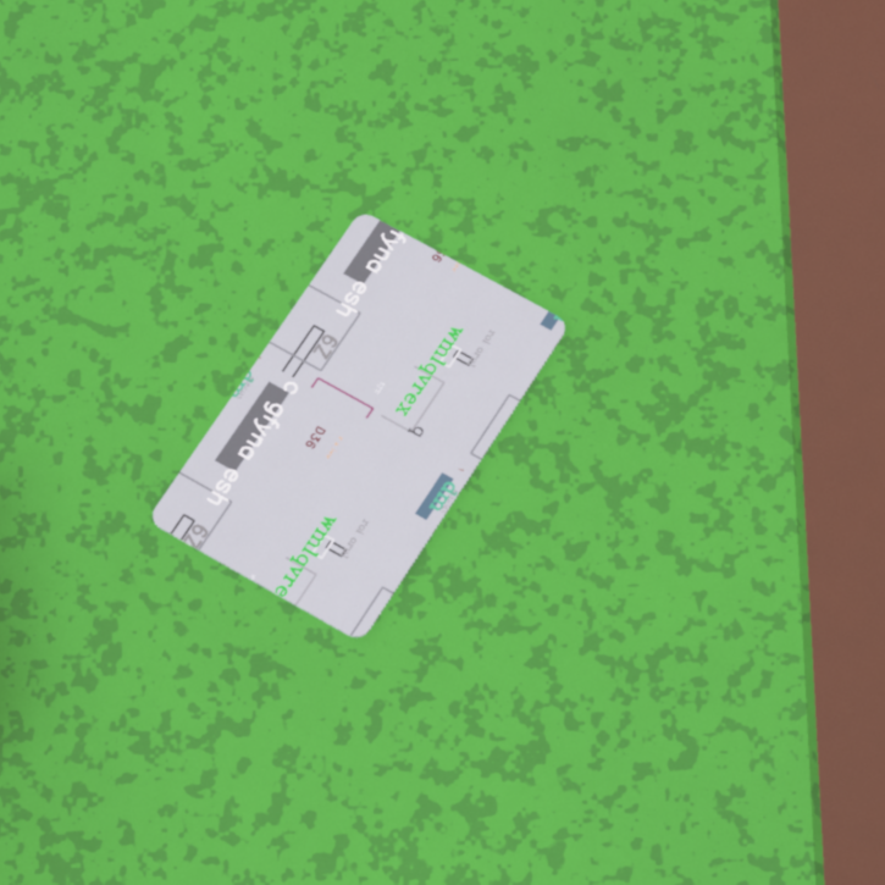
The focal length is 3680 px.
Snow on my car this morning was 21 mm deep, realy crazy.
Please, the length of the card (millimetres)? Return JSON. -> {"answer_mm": 86}
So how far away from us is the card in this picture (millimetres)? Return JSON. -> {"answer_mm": 795}
